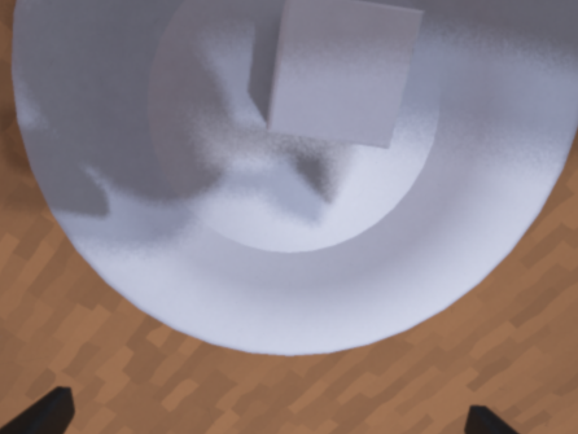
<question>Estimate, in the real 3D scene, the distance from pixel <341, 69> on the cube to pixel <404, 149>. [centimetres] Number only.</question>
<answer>7.1</answer>
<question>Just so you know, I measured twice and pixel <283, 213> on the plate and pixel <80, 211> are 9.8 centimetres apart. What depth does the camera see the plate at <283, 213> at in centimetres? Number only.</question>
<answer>20.3</answer>
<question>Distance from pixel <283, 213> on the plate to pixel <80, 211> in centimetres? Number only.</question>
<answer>9.8</answer>
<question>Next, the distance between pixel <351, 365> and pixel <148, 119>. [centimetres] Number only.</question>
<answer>18</answer>
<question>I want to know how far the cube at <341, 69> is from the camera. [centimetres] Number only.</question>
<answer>14.2</answer>
